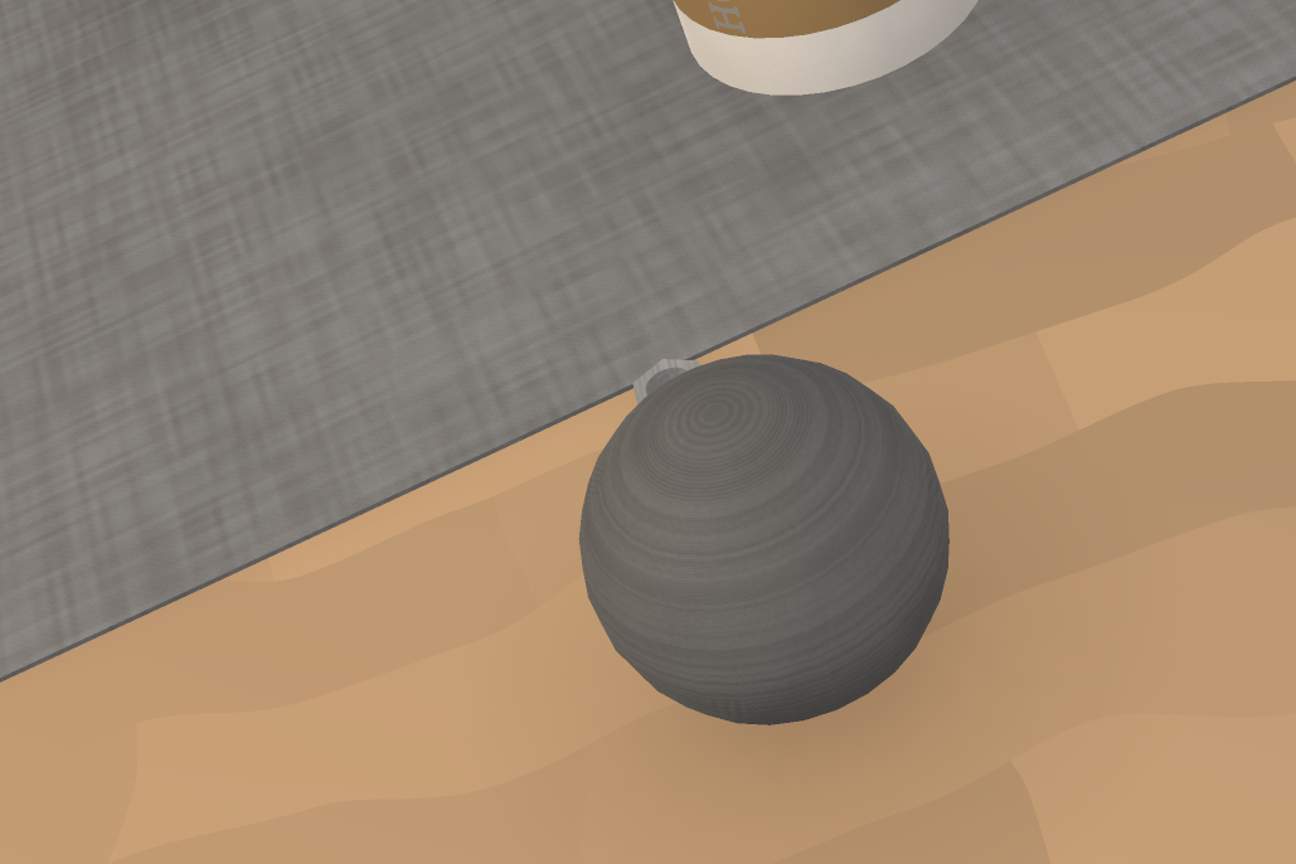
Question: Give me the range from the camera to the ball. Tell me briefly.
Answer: About 0.323 meters.

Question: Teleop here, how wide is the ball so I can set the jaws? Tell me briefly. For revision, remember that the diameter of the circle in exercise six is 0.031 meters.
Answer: My estimate is 0.055 meters.

